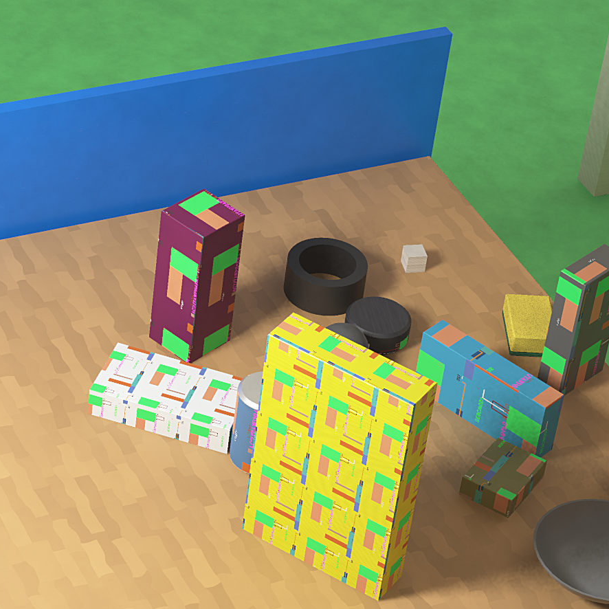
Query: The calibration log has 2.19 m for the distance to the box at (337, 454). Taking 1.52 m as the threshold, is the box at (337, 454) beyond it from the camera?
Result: yes
